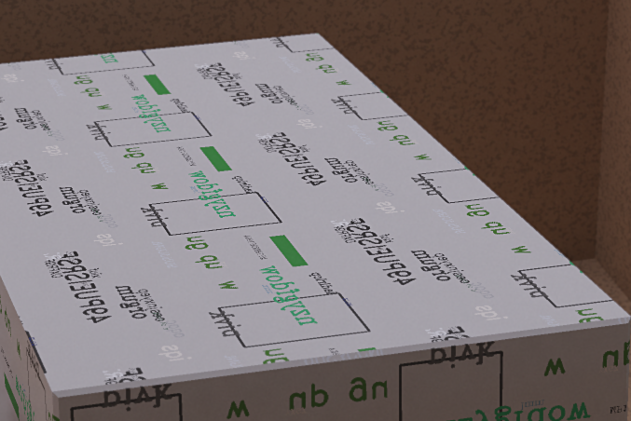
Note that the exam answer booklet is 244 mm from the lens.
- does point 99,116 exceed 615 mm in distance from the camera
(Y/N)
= N.
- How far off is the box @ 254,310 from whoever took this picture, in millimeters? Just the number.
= 393
